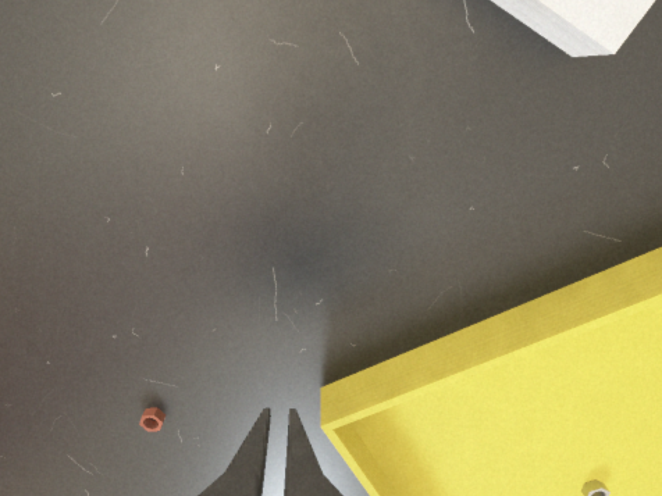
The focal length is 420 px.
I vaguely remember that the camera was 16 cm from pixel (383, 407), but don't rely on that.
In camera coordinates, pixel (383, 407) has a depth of 15.8 cm.
